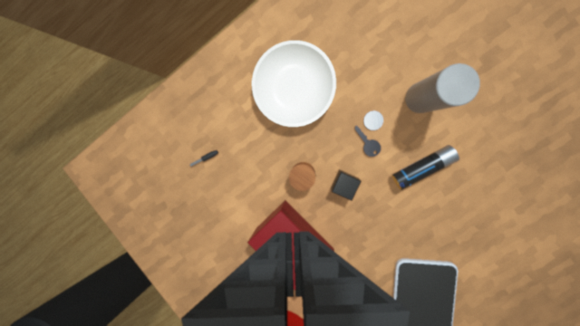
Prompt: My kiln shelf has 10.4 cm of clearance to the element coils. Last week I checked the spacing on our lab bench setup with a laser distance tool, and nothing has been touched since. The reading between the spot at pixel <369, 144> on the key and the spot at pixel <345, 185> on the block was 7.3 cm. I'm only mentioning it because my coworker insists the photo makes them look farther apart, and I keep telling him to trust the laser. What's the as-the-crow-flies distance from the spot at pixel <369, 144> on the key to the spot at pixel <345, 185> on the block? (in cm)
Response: 7.3 cm

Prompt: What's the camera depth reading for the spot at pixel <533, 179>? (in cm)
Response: 40.6 cm

